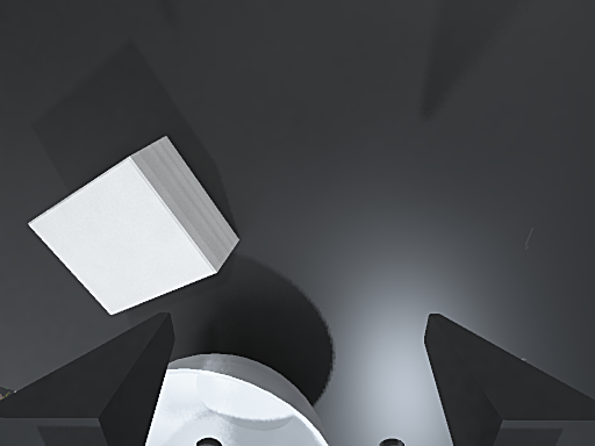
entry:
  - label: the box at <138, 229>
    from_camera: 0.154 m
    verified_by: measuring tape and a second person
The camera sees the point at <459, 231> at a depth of 0.153 m.
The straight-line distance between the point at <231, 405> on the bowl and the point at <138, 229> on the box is 0.142 m.
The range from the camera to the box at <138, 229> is 0.154 m.
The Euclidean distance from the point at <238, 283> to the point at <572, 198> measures 0.145 m.
